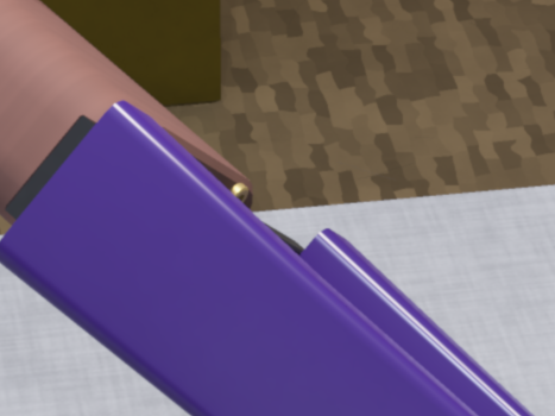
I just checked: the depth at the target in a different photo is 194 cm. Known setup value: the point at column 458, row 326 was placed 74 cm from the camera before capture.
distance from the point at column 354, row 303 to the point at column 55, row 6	142 cm
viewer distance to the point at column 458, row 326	74 cm
